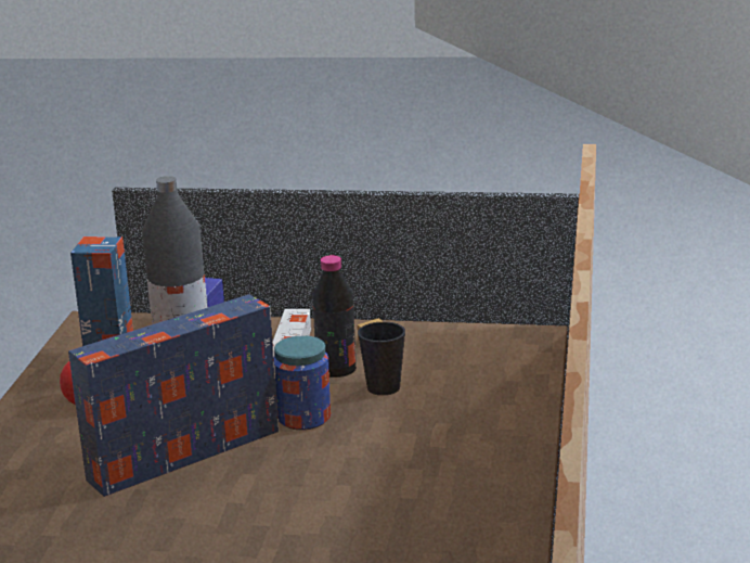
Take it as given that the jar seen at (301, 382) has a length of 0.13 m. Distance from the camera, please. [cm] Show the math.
True size = 13.0 cm (from the question)
Edges: (299, 335), (304, 428)
Size in pixels = sqrt((304 - 299)**2 + (428 - 335)**2) = 93 px
Focal length ~ 1460 px
Distance = focal length * true size / size in pixels = 1460 * 13.0 / 93 = 204.1 cm
